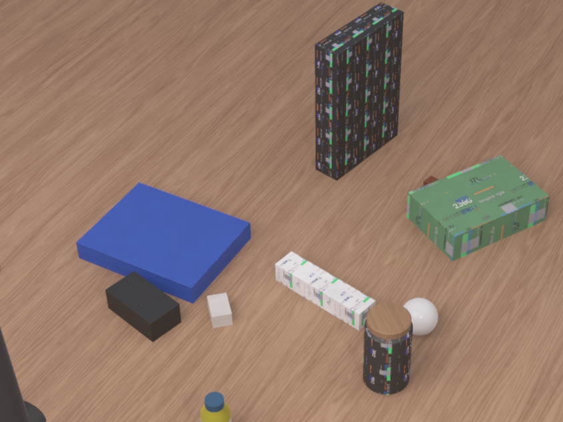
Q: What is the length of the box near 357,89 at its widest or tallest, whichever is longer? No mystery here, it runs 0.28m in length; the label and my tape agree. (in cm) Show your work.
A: True size = 28.0 cm (your figure)
Answer: 28.0 cm
